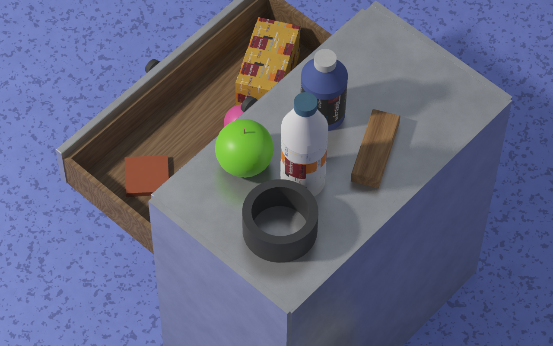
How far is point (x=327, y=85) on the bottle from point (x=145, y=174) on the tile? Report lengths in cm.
38
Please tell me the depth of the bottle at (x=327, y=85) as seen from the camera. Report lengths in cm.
232
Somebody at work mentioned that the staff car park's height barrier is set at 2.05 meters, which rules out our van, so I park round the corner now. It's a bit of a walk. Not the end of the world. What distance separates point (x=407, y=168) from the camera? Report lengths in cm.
237
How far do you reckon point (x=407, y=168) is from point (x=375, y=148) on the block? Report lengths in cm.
5
